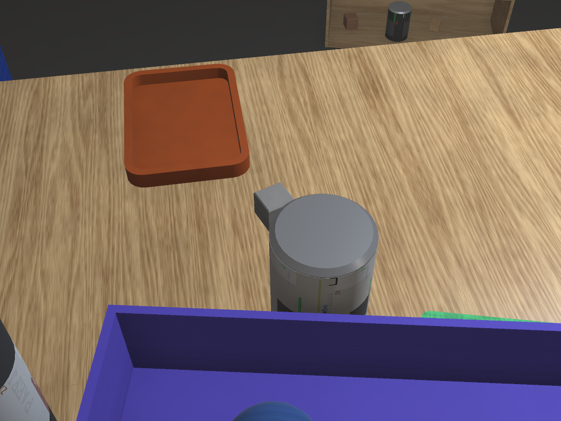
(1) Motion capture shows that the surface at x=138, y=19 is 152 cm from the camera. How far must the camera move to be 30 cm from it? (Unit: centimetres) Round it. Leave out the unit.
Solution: 122
